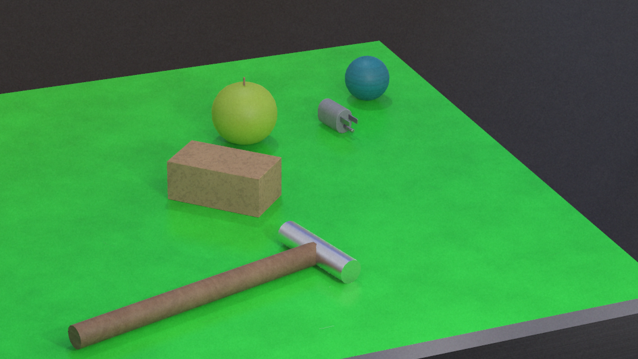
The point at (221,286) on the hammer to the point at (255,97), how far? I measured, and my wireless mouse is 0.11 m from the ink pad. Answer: around 0.38 m
